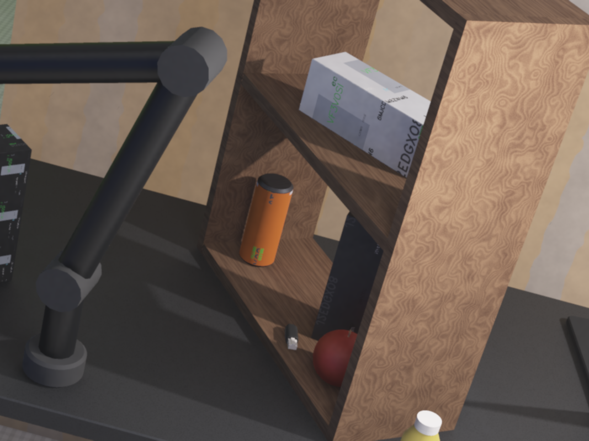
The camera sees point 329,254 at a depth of 2.09 m.
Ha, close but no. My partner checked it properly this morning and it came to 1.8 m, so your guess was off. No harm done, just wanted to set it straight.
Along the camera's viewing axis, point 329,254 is 1.8 m out.
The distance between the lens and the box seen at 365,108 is 1.48 m.
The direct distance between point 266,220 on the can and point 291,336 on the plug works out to 0.17 m.
